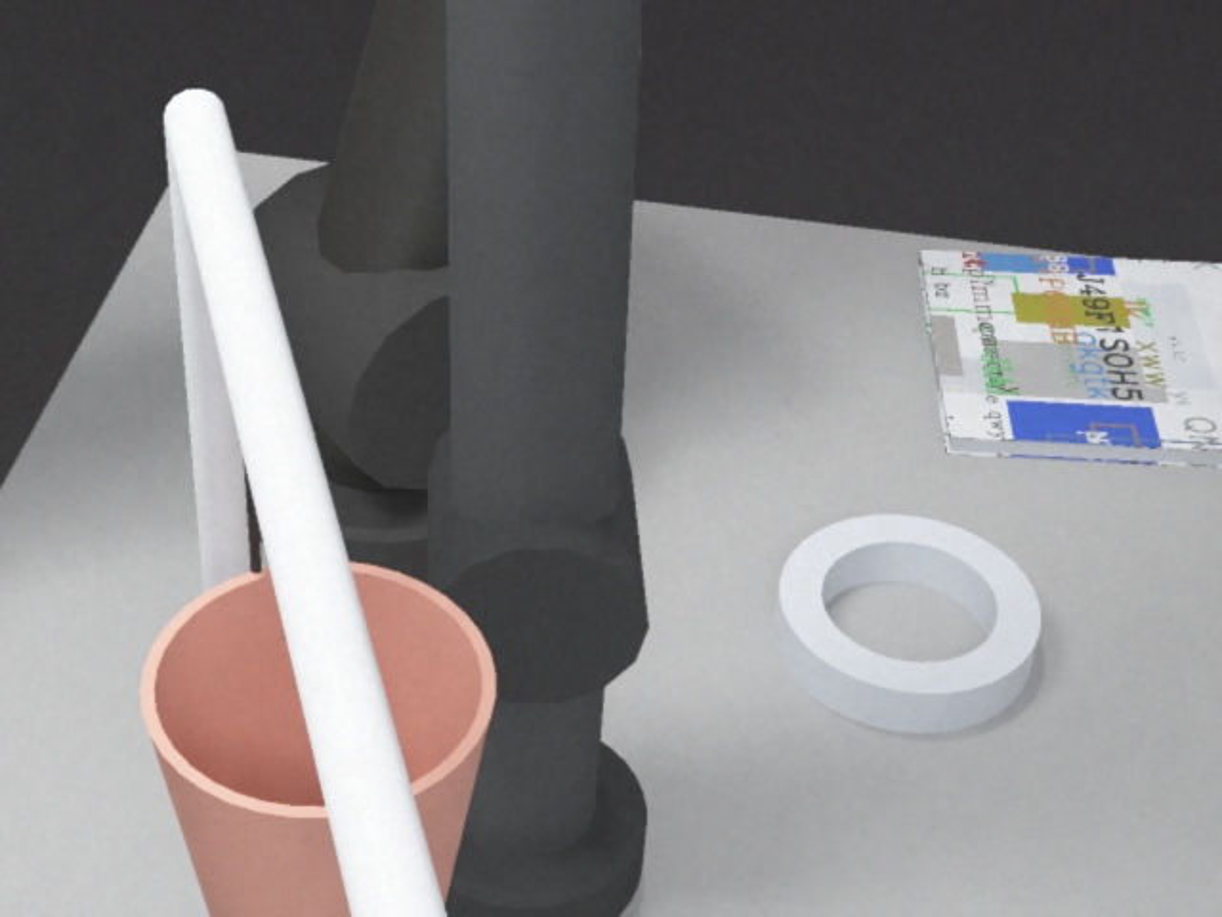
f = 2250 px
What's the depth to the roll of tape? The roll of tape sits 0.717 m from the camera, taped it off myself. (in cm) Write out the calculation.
Distance from the camera: about 71.7 cm (your figure)
No estimate is needed, so the answer is 71.7 cm.
